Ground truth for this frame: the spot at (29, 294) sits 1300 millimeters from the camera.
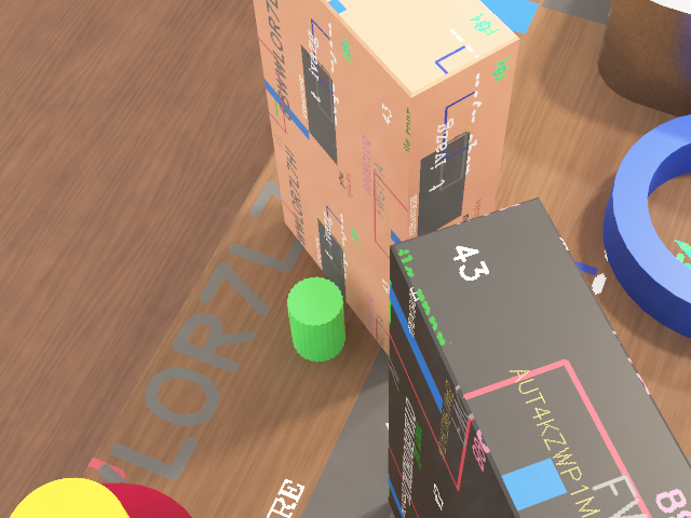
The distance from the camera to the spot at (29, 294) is 1300 millimeters.
